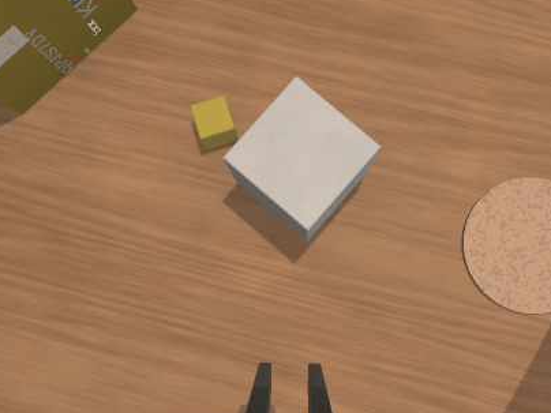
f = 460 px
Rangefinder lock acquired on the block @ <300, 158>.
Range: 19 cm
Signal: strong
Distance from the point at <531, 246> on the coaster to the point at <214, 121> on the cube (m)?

About 0.165 m

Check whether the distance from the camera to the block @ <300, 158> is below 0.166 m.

No

